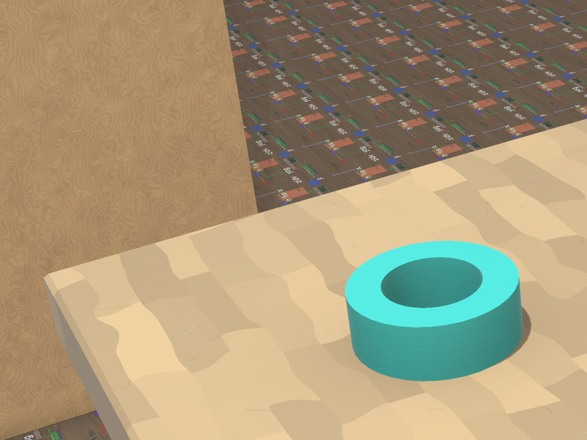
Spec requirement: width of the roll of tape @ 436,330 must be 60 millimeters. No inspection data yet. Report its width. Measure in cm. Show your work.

Distance from the camera ≈ 46.6 cm
Opposite edges: (348, 320), (520, 301)
Apparent span = √((520 - 348)² + (320 - 301)²) = 173 px
Focal length ≈ 1520 px
True span = distance from the camera · apparent span / focal length = 46.6 · 173 / 1520 = 5.3 cm
